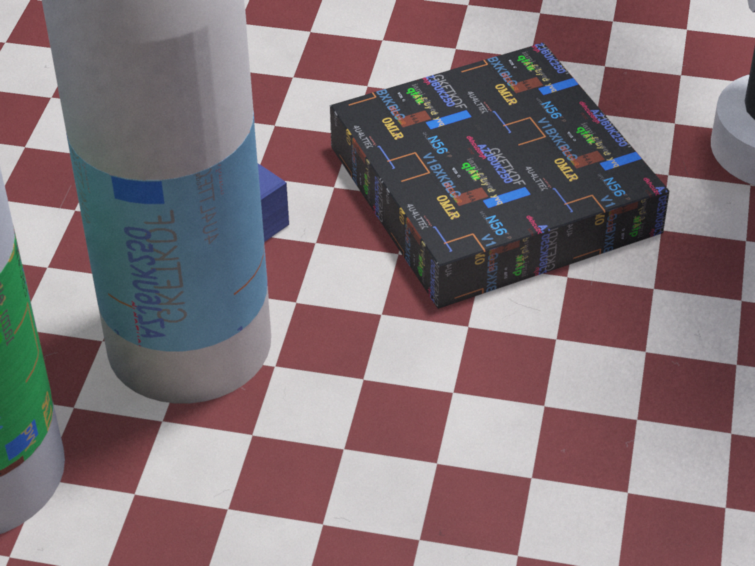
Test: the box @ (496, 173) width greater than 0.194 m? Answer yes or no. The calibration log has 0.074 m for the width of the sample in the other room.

No.

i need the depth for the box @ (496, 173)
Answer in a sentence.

The camera sees the box @ (496, 173) at a depth of 0.953 m.

